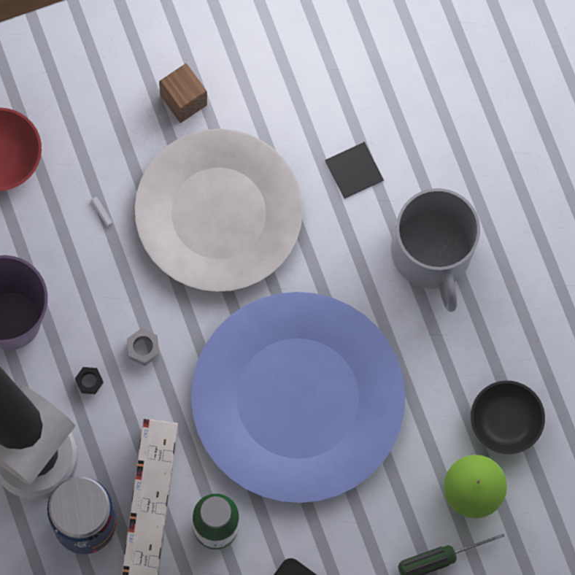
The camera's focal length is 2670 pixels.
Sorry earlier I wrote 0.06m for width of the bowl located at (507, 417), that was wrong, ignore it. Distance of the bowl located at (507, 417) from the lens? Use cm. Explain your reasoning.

True span ≈ 7.6 cm
Edges: (471, 417), (544, 417)
Span in pixels = 544 − 471 = 73 px
Depth = focal length × true span / span in pixels = 2670 × 7.6 / 73 = 278.0 cm
